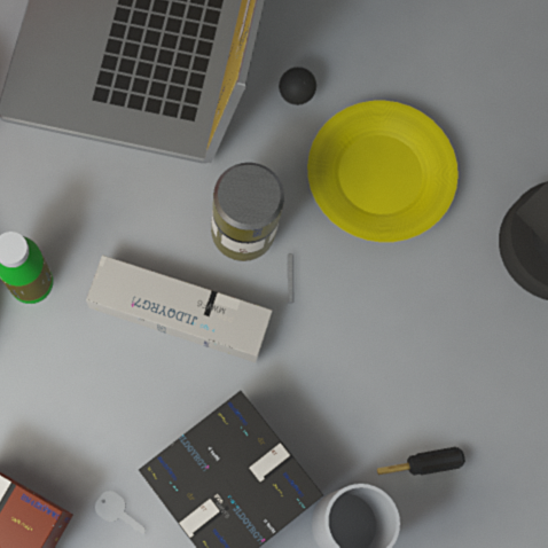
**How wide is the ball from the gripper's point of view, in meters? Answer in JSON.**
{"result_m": 0.038}

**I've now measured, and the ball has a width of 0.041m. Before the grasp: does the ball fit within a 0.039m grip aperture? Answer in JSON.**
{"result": false}

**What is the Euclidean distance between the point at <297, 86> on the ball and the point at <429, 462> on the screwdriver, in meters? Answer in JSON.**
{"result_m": 0.434}

